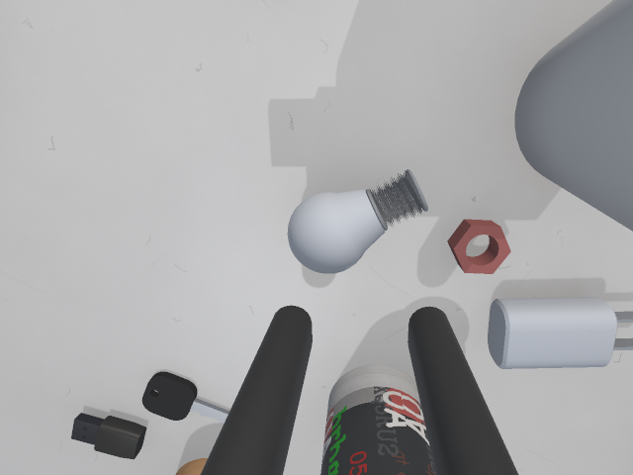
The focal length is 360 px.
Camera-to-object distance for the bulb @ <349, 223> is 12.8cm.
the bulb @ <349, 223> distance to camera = 12.8cm
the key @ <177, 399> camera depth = 18.9cm
